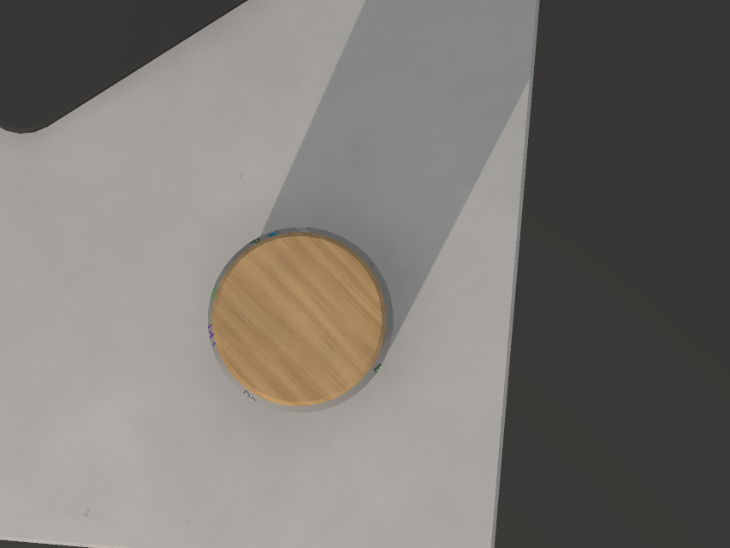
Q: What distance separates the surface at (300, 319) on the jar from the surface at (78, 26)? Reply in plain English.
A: Taking depth into account, the surface at (300, 319) on the jar and the surface at (78, 26) are 24.9 centimetres apart.
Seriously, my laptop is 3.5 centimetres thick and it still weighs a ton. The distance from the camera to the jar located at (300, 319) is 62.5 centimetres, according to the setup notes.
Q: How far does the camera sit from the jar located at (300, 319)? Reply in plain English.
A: The camera is separated from the jar located at (300, 319) by 62.5 centimetres.
